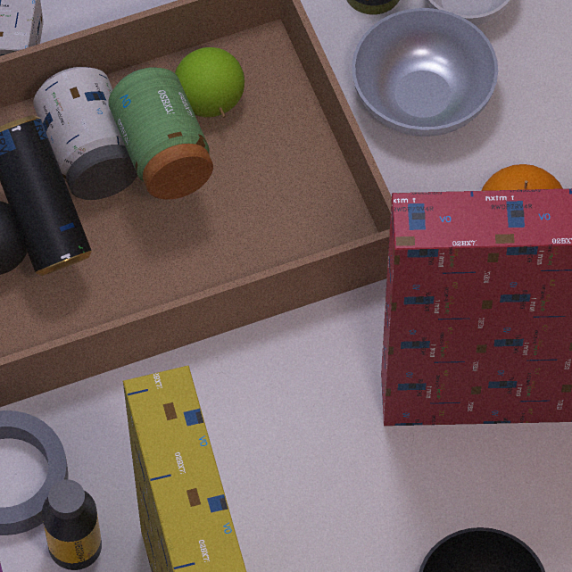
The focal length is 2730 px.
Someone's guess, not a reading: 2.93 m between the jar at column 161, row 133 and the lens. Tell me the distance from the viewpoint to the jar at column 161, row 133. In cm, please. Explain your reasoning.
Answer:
True span ≈ 6.6 cm
Edges: (127, 147), (196, 118)
Apparent span = √((196 − 127)² + (147 − 118)²) = 75 px
Distance from the camera = focal length × true span / apparent span = 2730 × 6.6 / 75 = 240.2 cm
